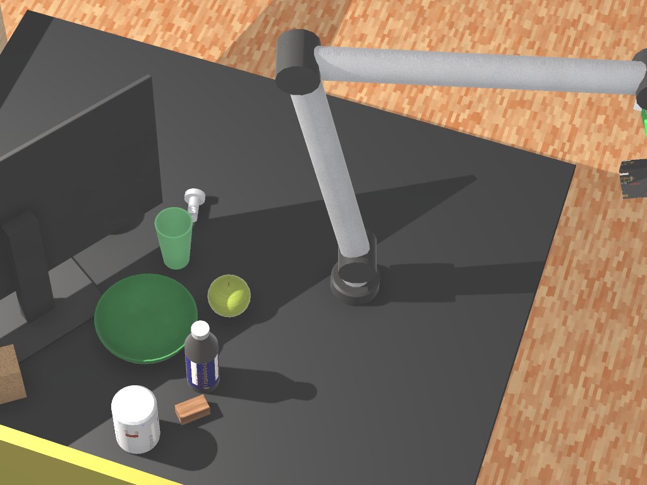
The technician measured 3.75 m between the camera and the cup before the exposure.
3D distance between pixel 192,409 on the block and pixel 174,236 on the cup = 0.45 m
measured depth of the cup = 3.75 m
